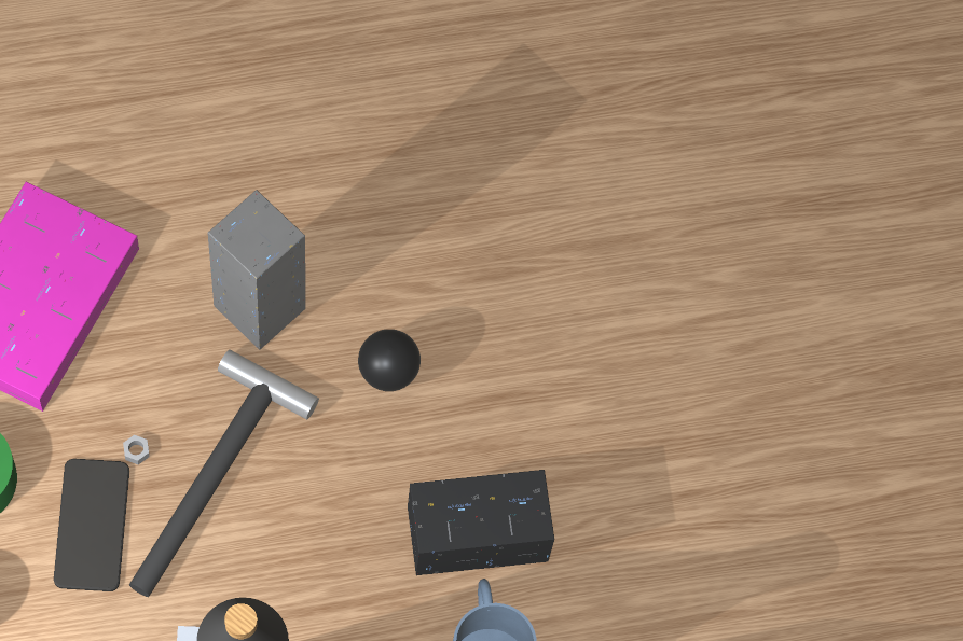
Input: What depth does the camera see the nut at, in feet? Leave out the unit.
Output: 9.5
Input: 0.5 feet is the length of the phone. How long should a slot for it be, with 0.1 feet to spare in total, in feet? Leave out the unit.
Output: 0.6
